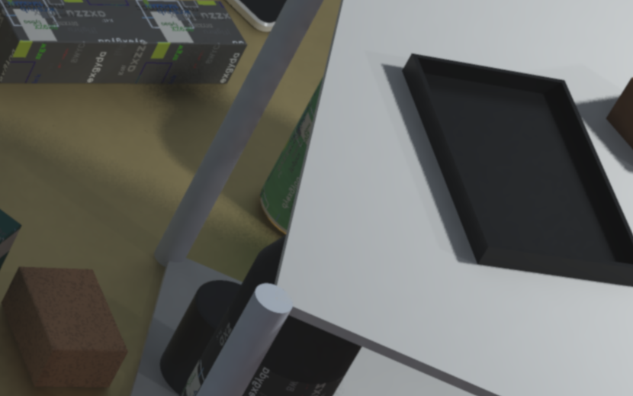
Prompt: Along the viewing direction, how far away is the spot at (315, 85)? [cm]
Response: Approx. 224cm.

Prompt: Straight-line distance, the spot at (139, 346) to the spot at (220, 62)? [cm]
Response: Approx. 29cm.

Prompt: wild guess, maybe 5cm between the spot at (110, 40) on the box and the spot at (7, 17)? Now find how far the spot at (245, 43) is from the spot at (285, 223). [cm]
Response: Approx. 15cm.

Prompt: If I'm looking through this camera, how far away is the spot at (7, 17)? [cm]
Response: Approx. 208cm.

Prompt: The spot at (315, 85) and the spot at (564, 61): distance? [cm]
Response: Approx. 48cm.

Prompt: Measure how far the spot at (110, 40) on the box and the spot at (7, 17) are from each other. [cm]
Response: Approx. 7cm.

